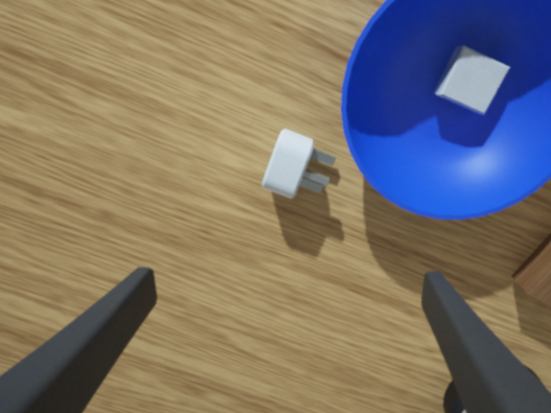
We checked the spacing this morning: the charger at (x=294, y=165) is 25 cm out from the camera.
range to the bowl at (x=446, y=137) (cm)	26.2
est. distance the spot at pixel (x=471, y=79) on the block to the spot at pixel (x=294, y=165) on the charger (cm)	12.4
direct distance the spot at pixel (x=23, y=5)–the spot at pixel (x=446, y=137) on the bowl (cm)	29.5
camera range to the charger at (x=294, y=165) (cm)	25
